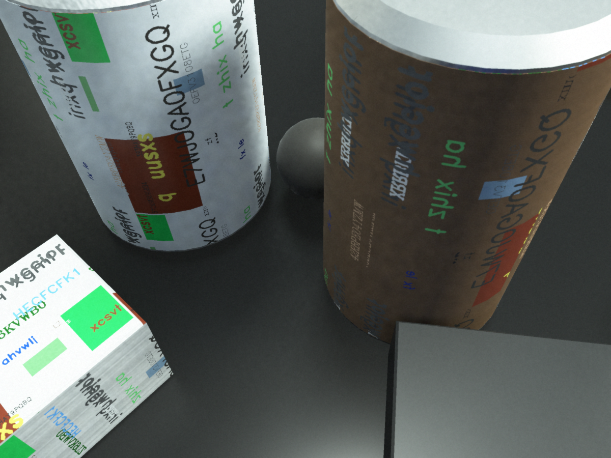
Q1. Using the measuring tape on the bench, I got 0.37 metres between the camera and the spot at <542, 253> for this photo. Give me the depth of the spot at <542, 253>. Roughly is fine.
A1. 0.37 metres.

